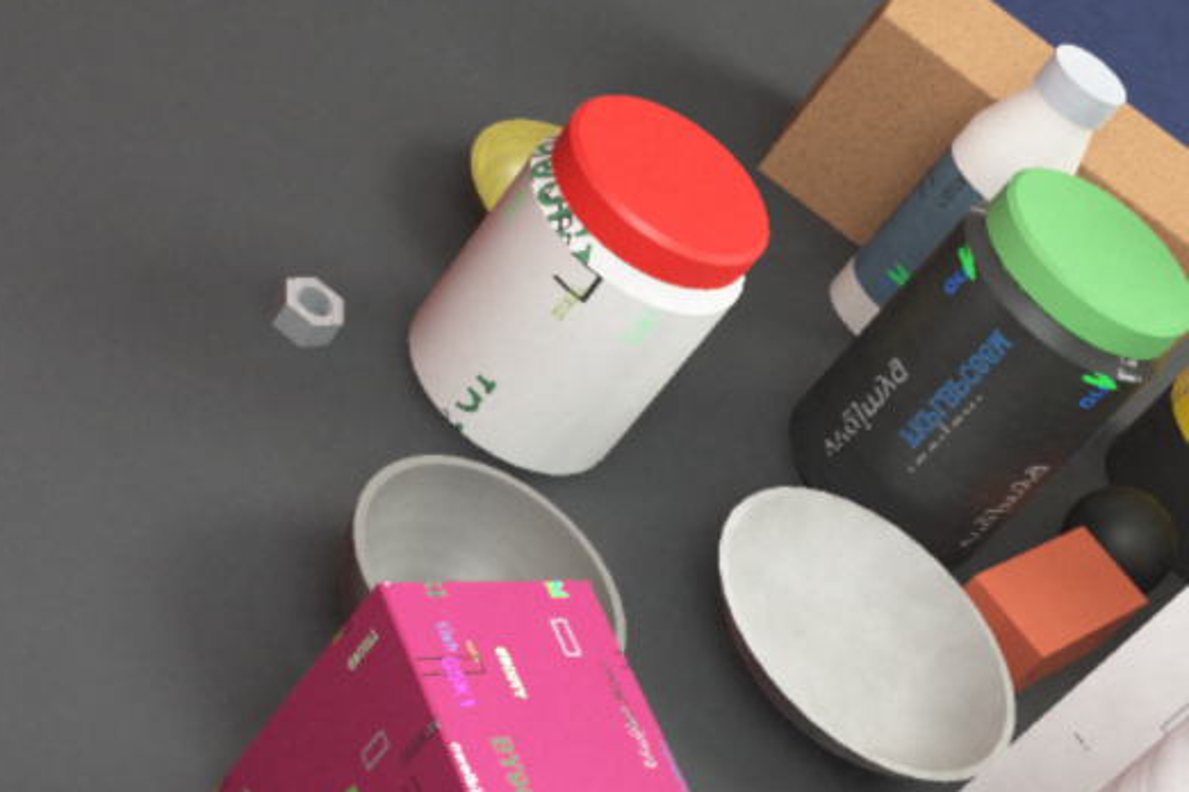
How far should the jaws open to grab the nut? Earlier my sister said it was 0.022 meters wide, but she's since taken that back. around 0.021 meters
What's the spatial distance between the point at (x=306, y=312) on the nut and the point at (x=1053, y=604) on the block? around 0.269 meters
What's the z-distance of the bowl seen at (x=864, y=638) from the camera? around 0.762 meters
